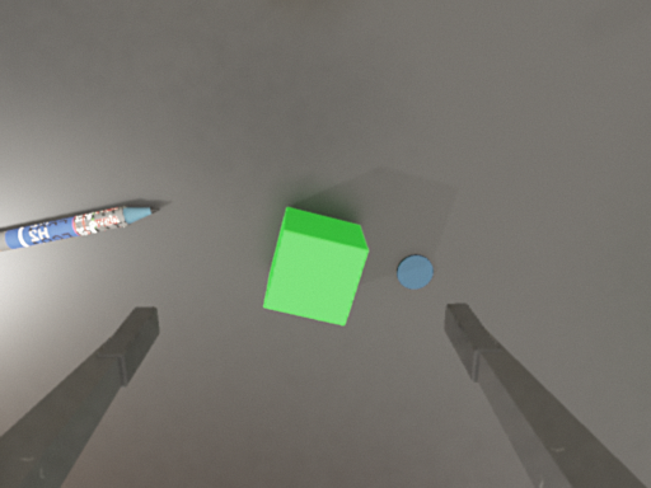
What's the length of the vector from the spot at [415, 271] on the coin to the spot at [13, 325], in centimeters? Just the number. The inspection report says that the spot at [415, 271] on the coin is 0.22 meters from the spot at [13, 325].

22

